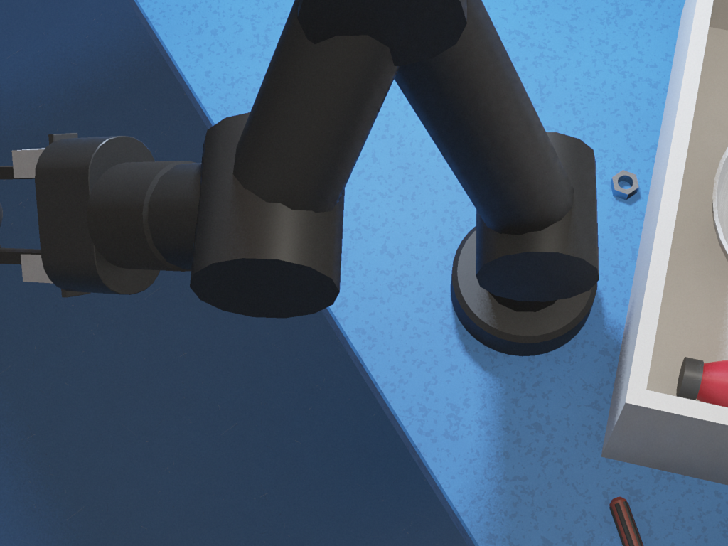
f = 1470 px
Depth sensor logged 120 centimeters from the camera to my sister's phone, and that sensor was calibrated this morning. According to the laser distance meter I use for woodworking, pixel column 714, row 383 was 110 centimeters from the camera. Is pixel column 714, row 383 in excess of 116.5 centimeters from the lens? no
